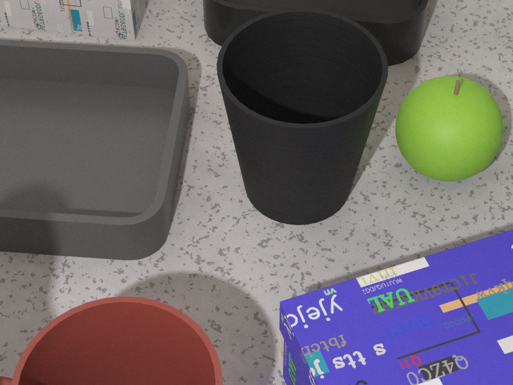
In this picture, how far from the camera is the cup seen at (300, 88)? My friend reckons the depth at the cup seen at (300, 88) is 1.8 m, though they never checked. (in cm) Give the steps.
Physical span ≈ 8.5 cm
Edges: (221, 89), (367, 137)
Span in pixels = √((367 - 221)² + (137 - 89)²) = 154 px
Focal length ≈ 1070 px
Depth = focal length · physical span / span in pixels = 1070 · 8.5 / 154 = 59.1 cm
